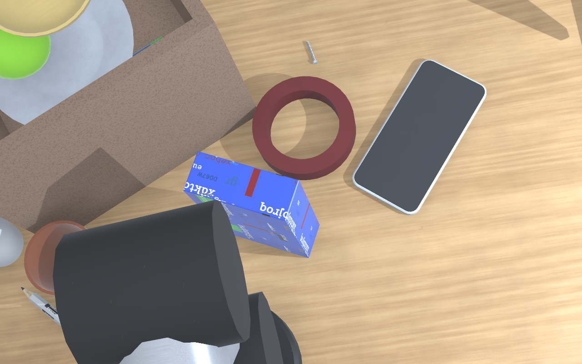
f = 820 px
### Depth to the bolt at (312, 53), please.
89.5 centimeters

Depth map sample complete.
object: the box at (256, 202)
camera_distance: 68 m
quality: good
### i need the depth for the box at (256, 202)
68 m can't be right. It looks like about 68.2 centimeters.

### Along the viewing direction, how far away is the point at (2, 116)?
92.6 centimeters

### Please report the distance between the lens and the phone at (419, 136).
84.9 centimeters

